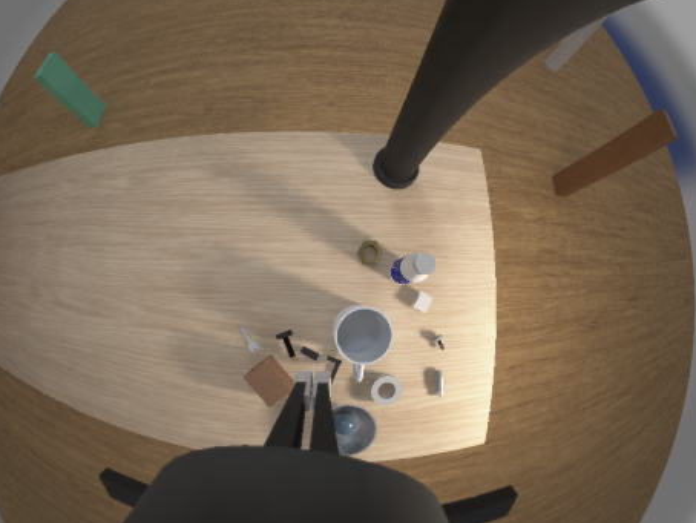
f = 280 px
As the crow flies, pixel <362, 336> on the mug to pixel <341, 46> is 172 cm.
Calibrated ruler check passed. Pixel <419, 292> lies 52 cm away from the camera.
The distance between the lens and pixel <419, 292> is 52 cm.
